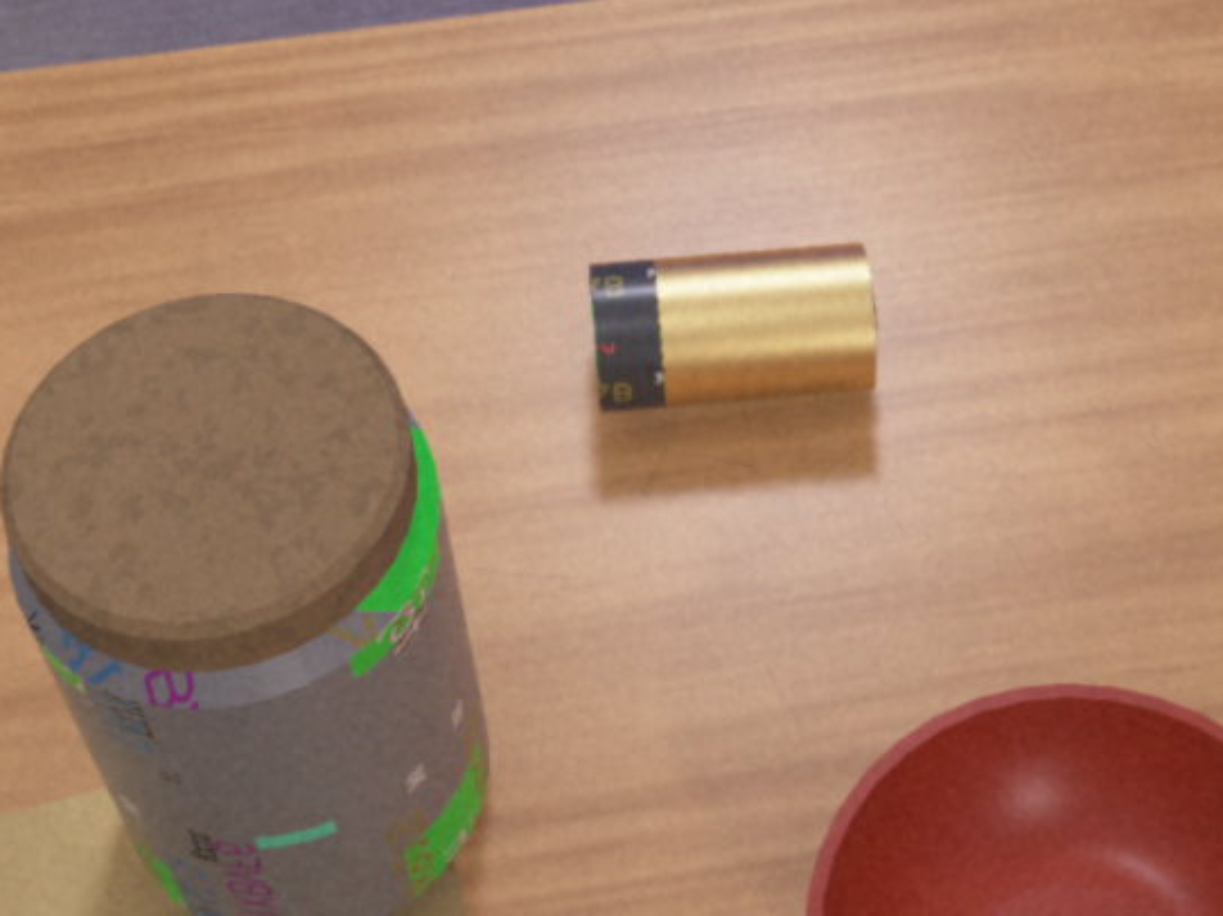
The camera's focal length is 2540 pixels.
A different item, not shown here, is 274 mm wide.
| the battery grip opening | 32 mm. |
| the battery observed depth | 547 mm. |
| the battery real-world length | 61 mm. |
